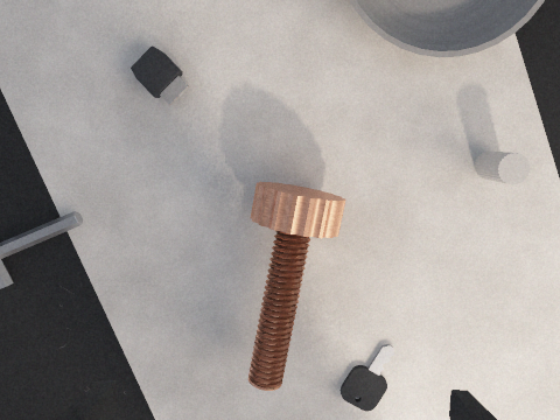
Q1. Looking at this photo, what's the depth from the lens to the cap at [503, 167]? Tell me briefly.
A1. Close to 23.7 cm.

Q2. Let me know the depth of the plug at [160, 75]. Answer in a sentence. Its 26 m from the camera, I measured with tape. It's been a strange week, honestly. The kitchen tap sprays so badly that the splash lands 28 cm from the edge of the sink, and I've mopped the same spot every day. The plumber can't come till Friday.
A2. About 25.8 cm, going by the photo. Is 26 m a typo?

